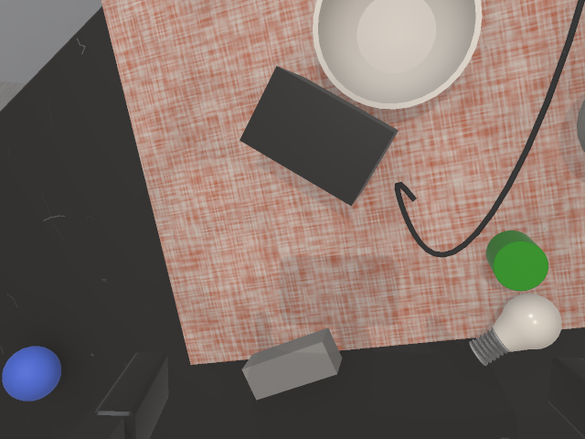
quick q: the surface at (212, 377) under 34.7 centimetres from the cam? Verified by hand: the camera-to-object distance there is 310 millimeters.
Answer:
Yes.
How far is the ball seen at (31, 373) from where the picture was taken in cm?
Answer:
30.6
